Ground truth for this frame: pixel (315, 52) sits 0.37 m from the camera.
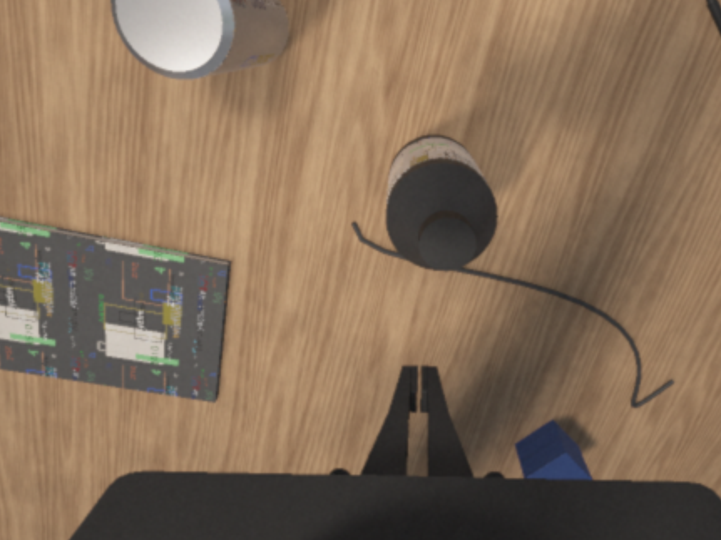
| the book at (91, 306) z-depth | 0.455 m |
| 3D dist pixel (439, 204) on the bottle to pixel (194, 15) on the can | 0.144 m |
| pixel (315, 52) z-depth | 0.37 m |
